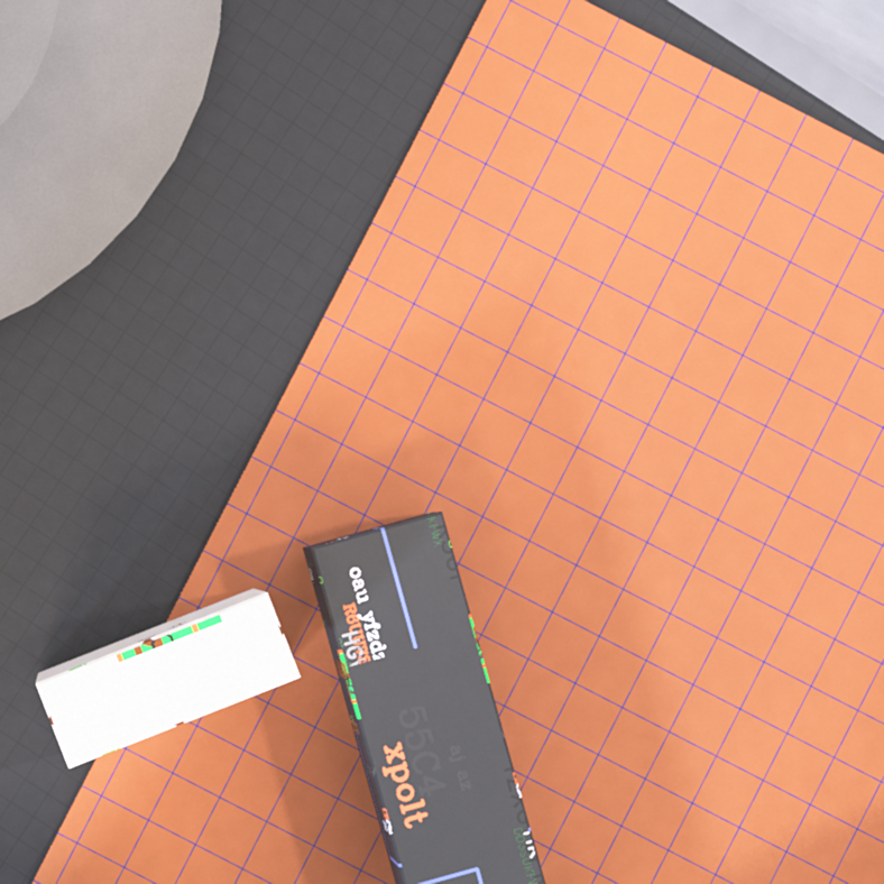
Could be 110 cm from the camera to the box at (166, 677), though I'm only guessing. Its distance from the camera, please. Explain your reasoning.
Physical span ≈ 2.9 cm
Edge pixels: (148, 629), (184, 721)
Span in the image = √((184 − 148)² + (721 − 629)²) = 99 px
Focal length ≈ 3190 px
Depth = focal length × physical span ÷ span in the image = 3190 × 2.9 ÷ 99 = 93.4 cm
